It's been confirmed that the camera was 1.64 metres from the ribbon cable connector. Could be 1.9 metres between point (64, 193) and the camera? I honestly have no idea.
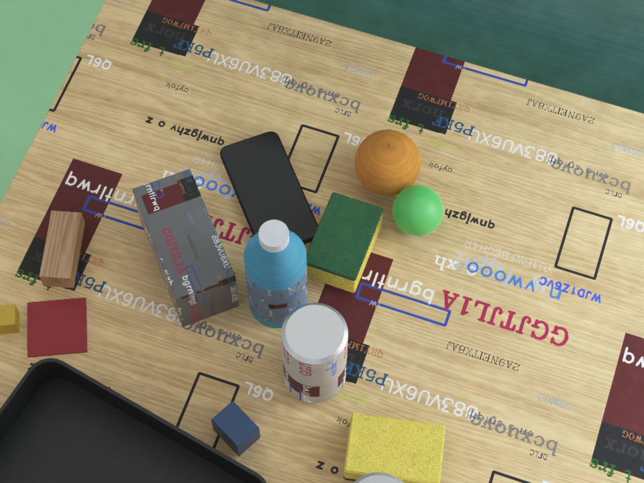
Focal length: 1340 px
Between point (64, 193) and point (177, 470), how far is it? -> Looks like 0.36 metres.
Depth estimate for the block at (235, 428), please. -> Close to 1.37 metres.
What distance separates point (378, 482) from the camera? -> Roughly 1.25 metres from the viewpoint.
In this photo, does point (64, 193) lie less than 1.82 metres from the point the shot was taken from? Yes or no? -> yes
